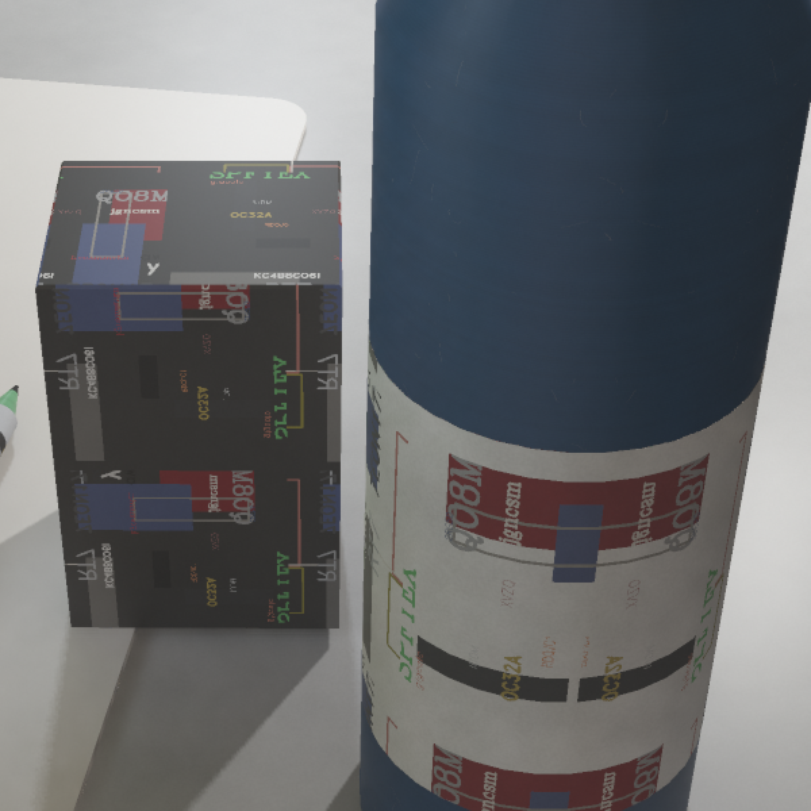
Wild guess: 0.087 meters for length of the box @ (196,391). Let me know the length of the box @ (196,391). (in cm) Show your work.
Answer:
Depth ≈ 56.2 cm
Endpoints: (188, 161), (188, 627)
Span in the image = 627 − 161 = 466 px
Focal length ≈ 1940 px
Actual span = depth × span in the image / focal length = 56.2 × 466 / 1940 = 13.5 cm
